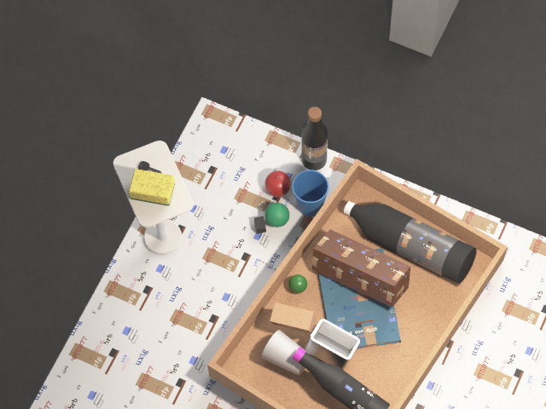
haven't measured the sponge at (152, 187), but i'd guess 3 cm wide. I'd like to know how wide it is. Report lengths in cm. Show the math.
Distance from the camera ≈ 353.0 cm
Opposite edges: (131, 183), (173, 191)
Size in the image = √((173 - 131)² + (191 - 183)²) = 43 px
Focal length ≈ 1670 px
Real size = distance from the camera · size in the image / focal length = 353.0 · 43 / 1670 = 9.1 cm
